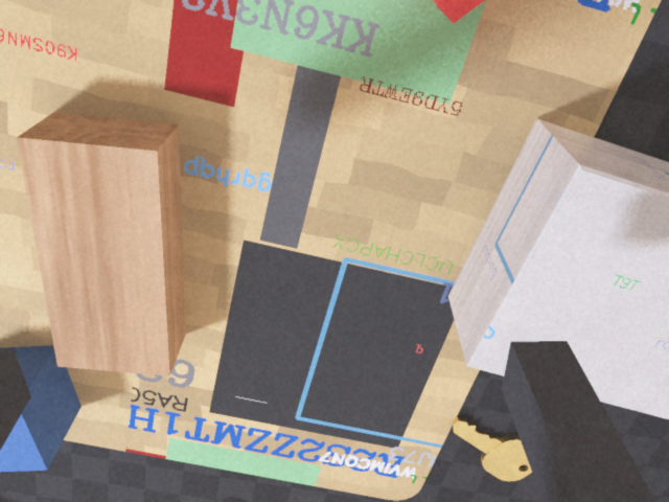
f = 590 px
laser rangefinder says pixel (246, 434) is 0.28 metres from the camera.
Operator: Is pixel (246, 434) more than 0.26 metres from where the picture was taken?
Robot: Yep
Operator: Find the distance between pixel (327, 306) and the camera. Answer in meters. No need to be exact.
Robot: 0.24
